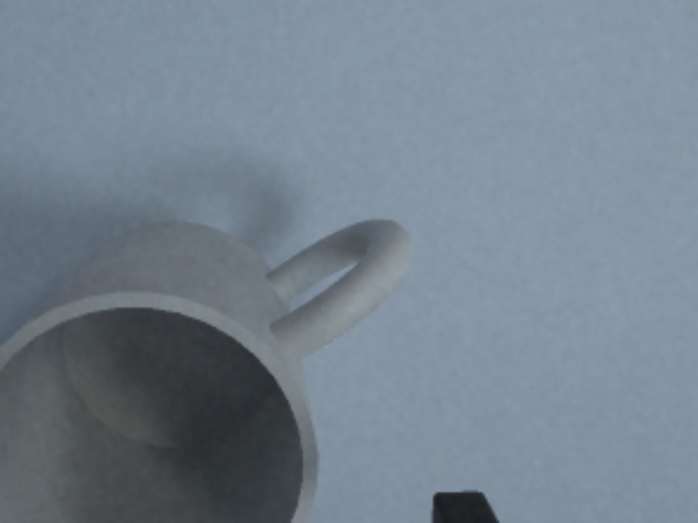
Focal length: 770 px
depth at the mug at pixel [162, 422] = 233mm
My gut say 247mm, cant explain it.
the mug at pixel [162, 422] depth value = 233mm
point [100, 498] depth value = 197mm
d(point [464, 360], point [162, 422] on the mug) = 94mm
